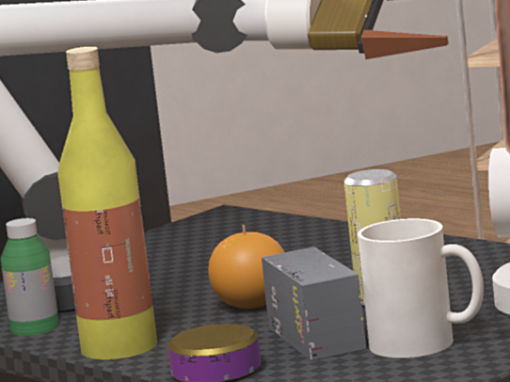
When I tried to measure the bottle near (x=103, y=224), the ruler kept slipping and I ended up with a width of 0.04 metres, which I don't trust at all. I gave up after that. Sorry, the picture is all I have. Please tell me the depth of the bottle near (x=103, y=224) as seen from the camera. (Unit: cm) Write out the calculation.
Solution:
Real span ≈ 7.5 cm
Opposite edges: (62, 207), (138, 198)
Apparent span = √((138 − 62)² + (207 − 198)²) = 77 px
Focal length ≈ 2130 px
Depth = focal length × real span ÷ apparent span = 2130 × 7.5 ÷ 77 = 207.5 cm
